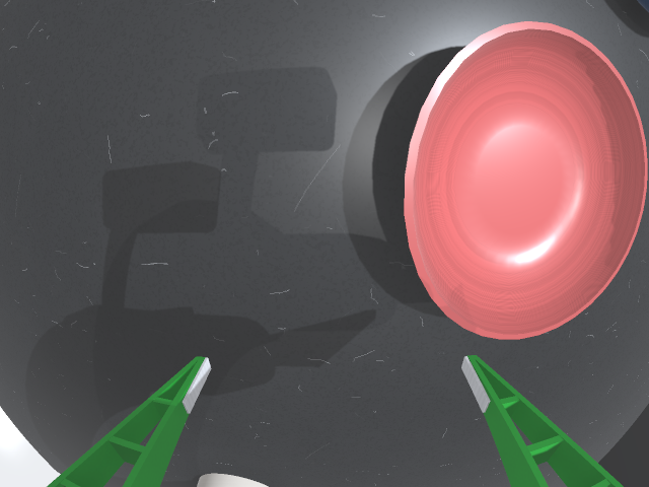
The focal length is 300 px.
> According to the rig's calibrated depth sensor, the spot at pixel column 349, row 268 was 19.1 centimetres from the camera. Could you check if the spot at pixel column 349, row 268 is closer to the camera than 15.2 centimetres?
No
